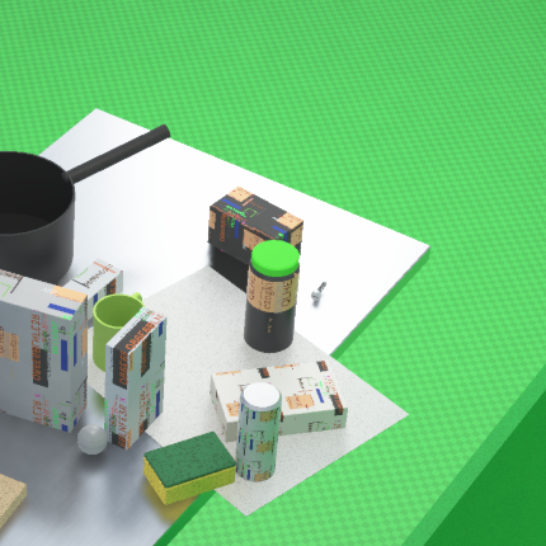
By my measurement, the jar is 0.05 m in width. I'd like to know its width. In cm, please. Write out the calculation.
True size ≈ 5.0 cm (from the question)
Answer: 5.0 cm
